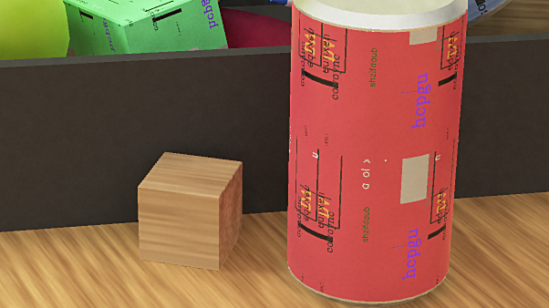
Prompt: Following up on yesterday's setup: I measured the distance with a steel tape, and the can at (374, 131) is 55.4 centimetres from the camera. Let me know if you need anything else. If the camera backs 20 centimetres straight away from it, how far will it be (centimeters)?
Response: 75.4 centimetres.

